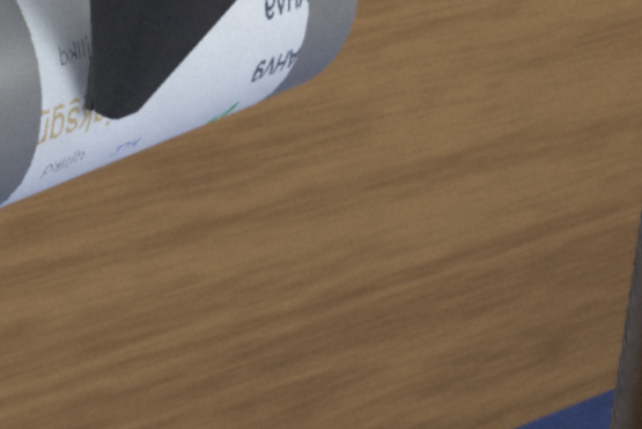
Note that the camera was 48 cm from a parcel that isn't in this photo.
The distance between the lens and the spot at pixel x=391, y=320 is 99 cm.
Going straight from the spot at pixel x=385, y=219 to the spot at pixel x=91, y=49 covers 44.1 cm.
